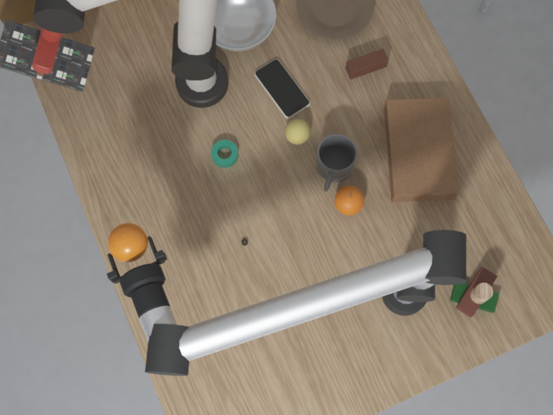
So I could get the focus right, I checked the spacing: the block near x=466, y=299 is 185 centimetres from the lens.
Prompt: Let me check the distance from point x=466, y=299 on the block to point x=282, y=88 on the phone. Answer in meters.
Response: 0.71 metres

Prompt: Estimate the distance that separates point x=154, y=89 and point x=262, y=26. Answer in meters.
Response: 0.33 metres

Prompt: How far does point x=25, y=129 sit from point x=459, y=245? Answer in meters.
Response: 2.24 metres

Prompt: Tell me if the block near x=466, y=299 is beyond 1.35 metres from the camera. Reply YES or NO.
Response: YES

